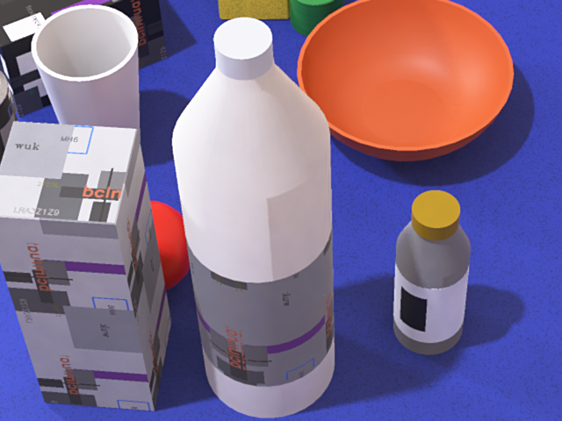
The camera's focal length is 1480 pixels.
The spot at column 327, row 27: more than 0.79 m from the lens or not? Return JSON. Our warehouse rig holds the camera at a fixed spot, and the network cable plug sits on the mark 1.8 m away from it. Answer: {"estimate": true}
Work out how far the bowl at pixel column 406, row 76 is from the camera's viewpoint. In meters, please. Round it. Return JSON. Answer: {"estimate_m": 1.16}
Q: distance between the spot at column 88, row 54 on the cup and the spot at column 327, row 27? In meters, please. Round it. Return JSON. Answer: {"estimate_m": 0.19}
